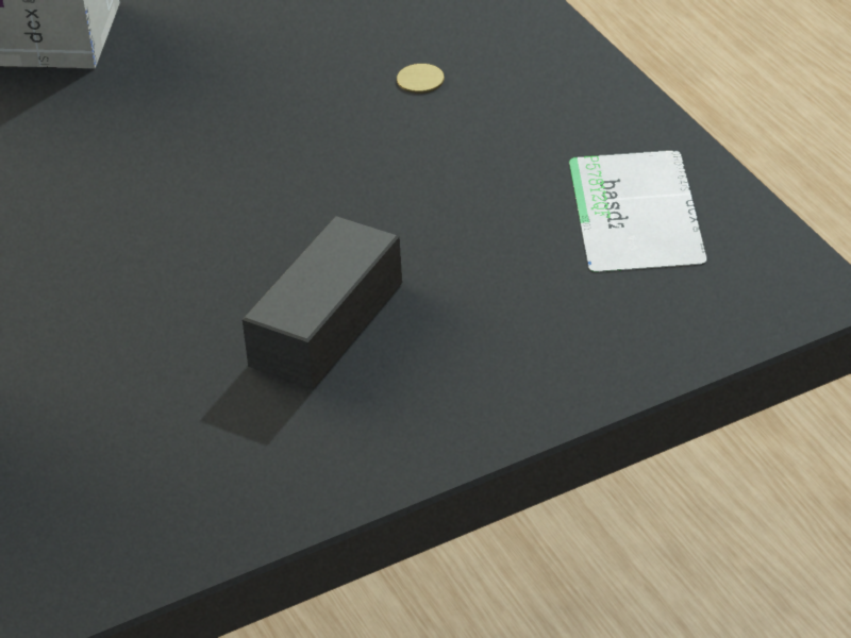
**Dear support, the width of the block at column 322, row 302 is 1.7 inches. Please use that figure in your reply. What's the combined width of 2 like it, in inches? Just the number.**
3.4

